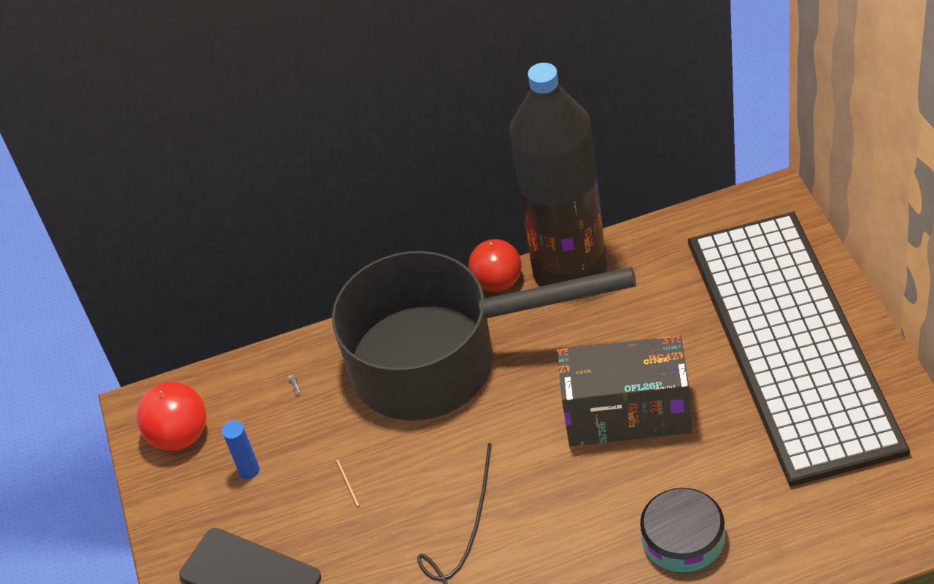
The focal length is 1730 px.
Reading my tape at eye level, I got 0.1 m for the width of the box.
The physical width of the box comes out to 0.1 m.
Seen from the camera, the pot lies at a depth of 1.52 m.
